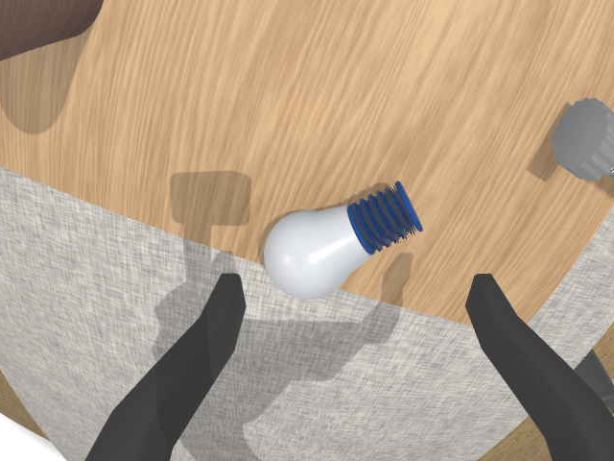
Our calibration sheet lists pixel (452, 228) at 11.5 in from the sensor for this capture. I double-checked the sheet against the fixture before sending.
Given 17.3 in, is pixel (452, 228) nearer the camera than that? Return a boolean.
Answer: True
